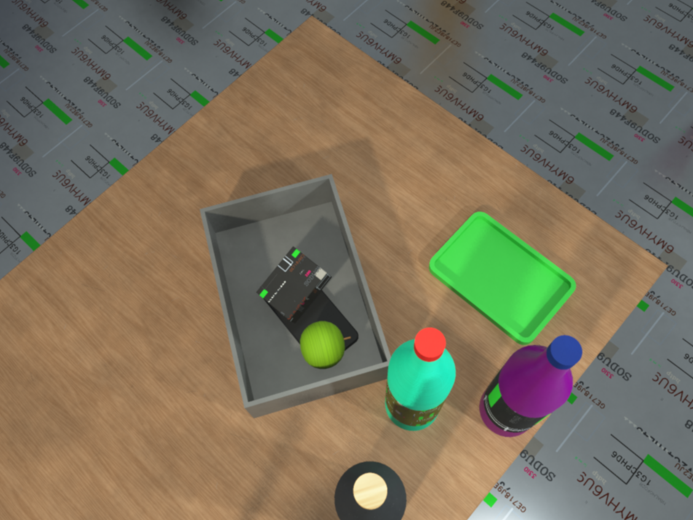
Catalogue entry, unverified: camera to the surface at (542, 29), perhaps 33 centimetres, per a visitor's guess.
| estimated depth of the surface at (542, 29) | 230 centimetres |
